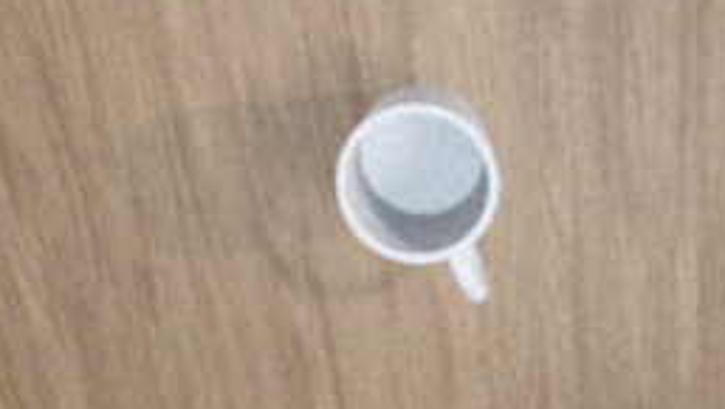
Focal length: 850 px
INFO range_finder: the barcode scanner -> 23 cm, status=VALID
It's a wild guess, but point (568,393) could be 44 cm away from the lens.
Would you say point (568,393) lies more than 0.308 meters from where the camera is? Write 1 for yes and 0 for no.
1
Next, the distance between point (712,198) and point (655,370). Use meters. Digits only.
0.108
